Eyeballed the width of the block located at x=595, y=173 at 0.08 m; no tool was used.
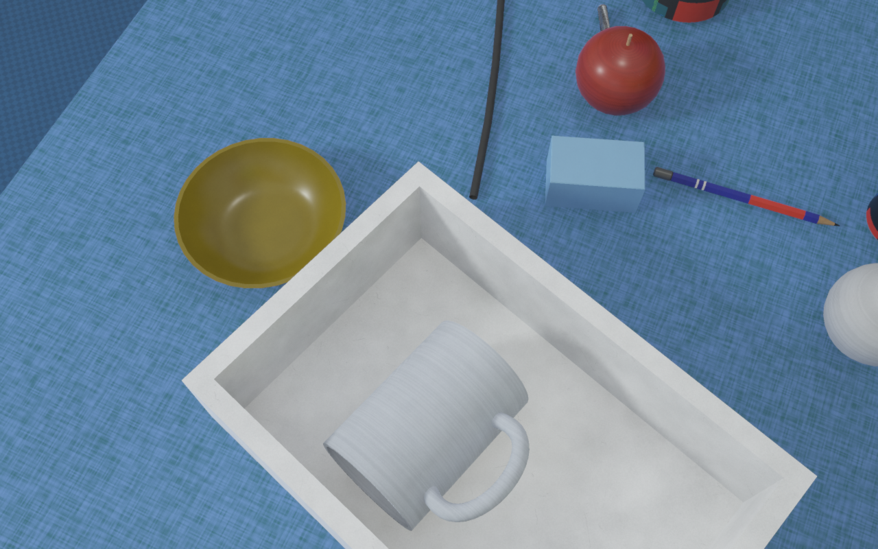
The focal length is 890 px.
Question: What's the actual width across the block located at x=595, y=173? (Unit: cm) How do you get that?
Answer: Distance ≈ 61.9 cm
Edges: (546, 170), (644, 177)
Apparent size = √((644 - 546)² + (177 - 170)²) = 98 px
Real size = distance · apparent size / focal length = 61.9 · 98 / 890 = 6.8 cm
